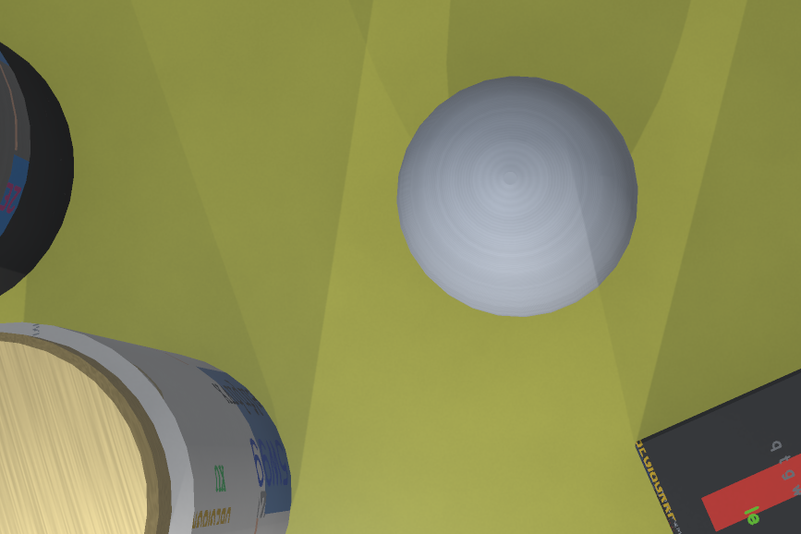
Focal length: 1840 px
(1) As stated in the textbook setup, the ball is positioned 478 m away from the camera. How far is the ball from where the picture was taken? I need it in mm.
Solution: It looks closer to 478 mm, so I'd double-check that 478 m.
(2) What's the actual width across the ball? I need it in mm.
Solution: 65 mm.
